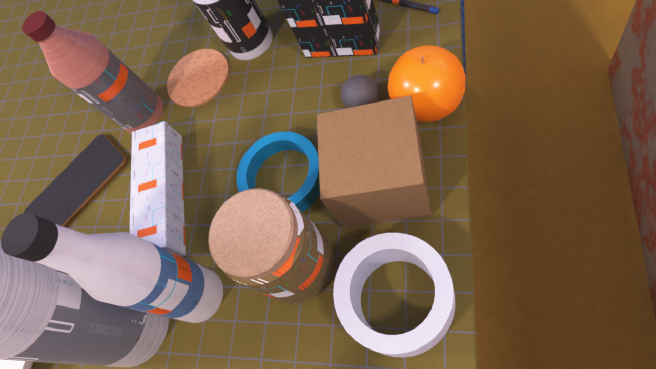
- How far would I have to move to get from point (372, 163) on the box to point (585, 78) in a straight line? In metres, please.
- 0.97 meters
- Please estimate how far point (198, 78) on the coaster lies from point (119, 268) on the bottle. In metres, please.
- 0.347 meters
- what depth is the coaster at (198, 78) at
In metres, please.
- 0.641 meters
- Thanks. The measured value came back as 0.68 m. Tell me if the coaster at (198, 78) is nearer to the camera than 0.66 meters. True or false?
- false
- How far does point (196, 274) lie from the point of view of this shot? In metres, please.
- 0.49 meters
